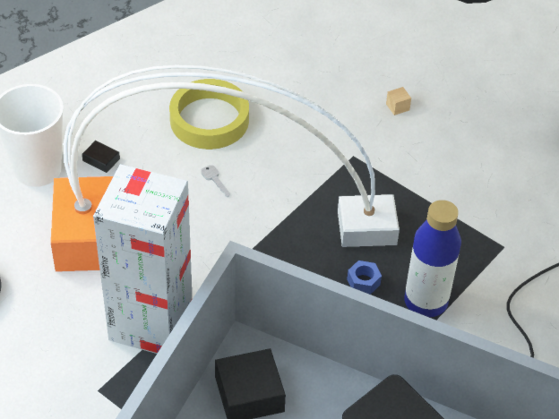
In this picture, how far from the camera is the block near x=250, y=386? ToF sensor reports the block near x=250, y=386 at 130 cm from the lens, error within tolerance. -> 130 cm
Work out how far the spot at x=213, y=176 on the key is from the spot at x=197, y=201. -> 4 cm
